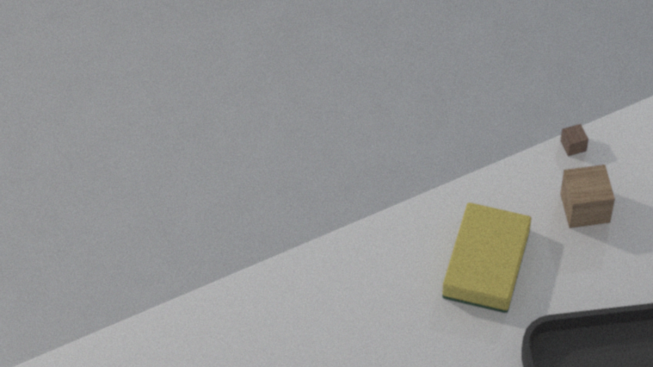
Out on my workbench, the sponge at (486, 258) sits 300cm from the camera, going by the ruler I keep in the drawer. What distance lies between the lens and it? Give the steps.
Depth: about 300.0 cm (from the question)
Answer: 300.0 cm
